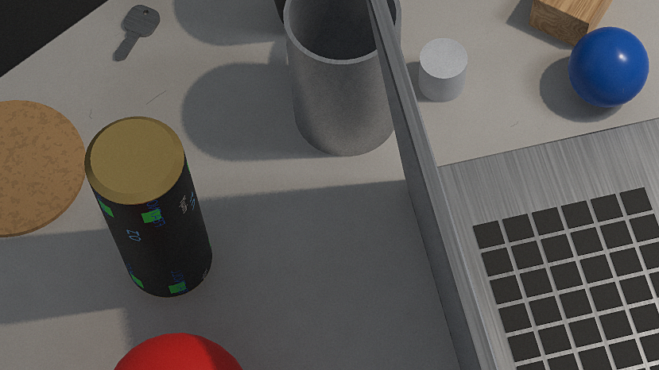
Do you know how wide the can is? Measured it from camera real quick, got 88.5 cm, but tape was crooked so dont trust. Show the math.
Distance from the camera ≈ 70.0 cm
Endpoints: (106, 221), (195, 192)
Size in pixels = sqrt((195 - 106)^2 + (221 - 192)^2) = 94 px
Focal length ≈ 1280 px
Actual size = distance from the camera * size in pixels / focal length = 70.0 * 94 / 1280 = 5.1 cm
